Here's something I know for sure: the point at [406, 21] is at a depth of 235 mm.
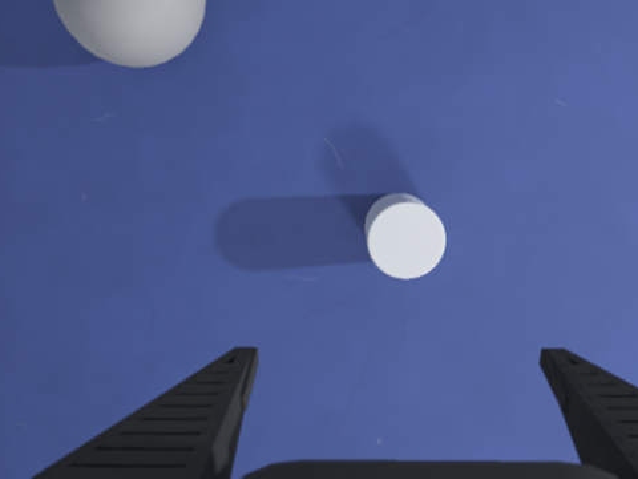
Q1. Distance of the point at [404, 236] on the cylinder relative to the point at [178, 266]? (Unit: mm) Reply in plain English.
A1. I get 101 mm.

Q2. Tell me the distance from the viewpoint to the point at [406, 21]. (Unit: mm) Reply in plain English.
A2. It's 235 mm.

